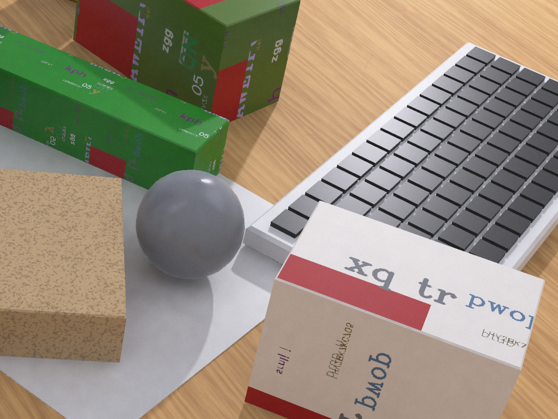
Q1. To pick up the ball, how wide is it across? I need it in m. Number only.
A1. 0.055

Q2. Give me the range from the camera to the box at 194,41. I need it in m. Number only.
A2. 0.735

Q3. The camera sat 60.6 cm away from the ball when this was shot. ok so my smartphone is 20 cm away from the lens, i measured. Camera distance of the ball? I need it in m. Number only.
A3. 0.606

